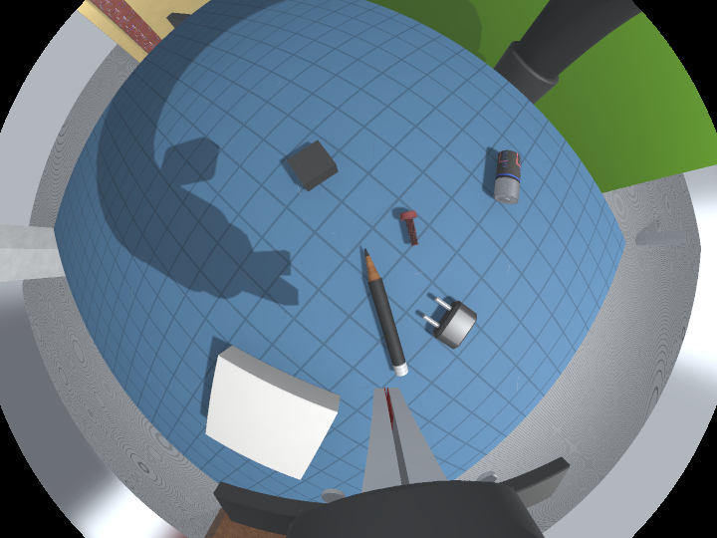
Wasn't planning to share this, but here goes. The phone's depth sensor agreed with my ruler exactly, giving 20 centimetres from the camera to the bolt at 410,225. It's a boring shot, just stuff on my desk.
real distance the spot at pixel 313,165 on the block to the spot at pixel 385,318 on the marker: 15 centimetres
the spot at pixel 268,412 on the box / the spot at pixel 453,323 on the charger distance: 19 centimetres
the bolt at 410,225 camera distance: 20 centimetres
